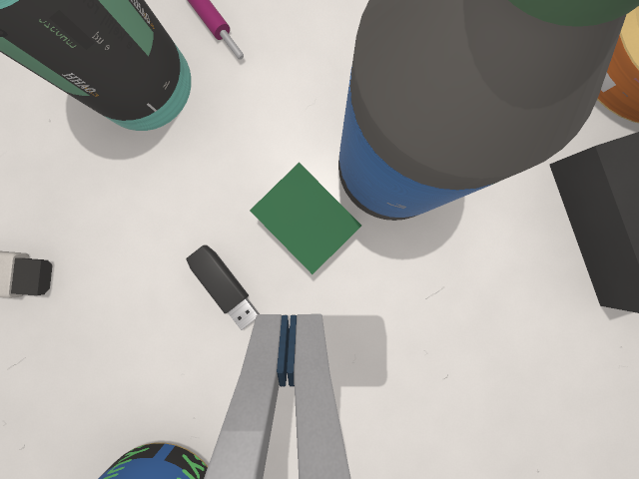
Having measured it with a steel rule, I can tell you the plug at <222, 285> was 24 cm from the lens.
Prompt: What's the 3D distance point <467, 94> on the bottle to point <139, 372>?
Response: about 27.2 cm

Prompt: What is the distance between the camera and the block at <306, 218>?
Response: about 22.1 cm

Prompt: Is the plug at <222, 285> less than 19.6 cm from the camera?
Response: nope

